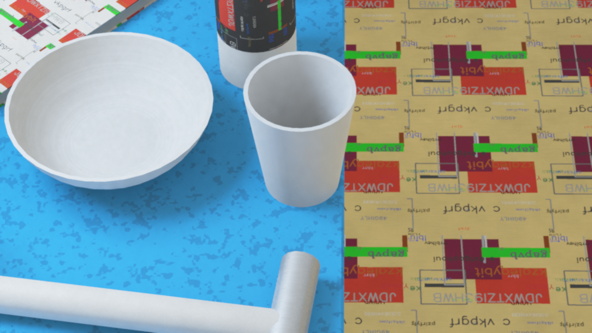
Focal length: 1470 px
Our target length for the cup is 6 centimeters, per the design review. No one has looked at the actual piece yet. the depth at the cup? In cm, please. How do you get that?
True size ≈ 10.8 cm
Edges: (289, 52), (326, 199)
Apparent size = √((326 − 289)² + (199 − 52)²) = 152 px
Distance from the camera = focal length × true size ÷ apparent size = 1470 × 10.8 ÷ 152 = 104.4 cm
